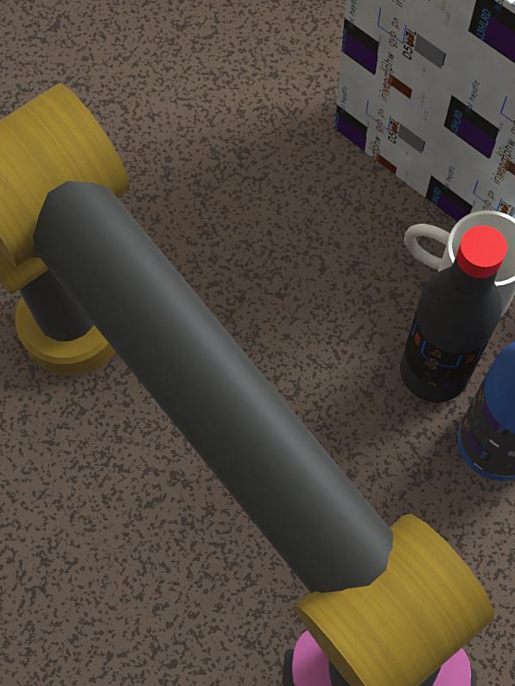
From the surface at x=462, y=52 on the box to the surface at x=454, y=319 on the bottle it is 195 mm.
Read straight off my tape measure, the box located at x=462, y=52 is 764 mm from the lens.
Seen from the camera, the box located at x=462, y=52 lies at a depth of 764 mm.
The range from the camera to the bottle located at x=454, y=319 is 745 mm.
